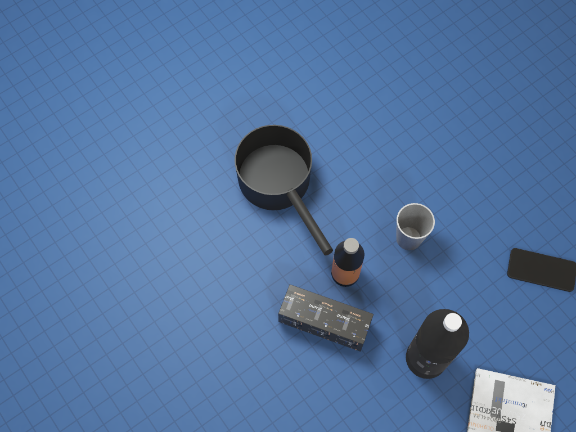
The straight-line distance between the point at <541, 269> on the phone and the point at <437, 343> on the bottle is 0.43 m.
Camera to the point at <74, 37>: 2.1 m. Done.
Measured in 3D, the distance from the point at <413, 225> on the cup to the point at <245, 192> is 0.38 m.
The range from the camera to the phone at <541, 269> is 1.88 m.
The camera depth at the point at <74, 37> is 2.1 m.
